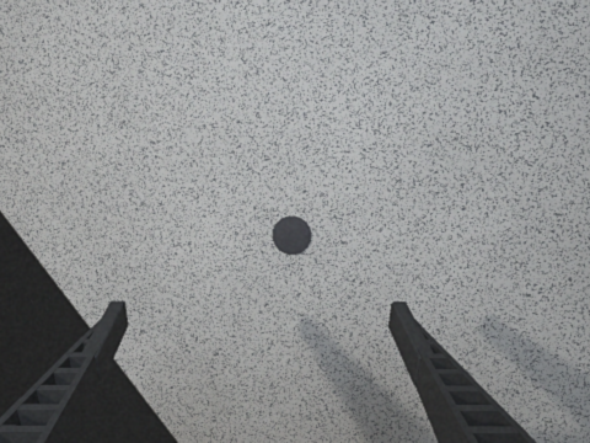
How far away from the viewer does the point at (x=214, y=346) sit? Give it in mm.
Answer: roughly 299 mm
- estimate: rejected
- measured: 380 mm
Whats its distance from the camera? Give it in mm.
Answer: 380 mm
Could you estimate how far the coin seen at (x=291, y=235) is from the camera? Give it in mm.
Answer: roughly 357 mm
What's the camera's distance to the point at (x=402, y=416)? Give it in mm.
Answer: roughly 370 mm
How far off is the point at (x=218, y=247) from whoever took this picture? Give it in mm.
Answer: roughly 368 mm
